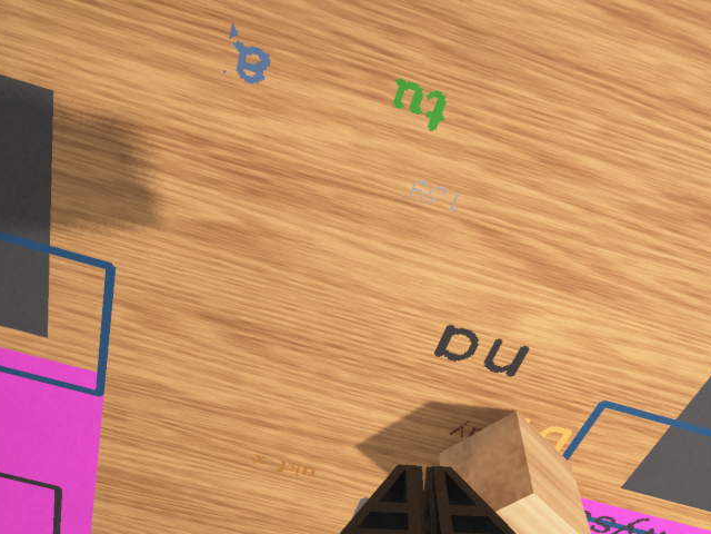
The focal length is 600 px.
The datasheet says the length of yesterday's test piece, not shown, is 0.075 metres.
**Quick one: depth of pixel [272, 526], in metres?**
0.241 metres.

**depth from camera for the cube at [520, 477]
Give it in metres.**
0.179 metres.

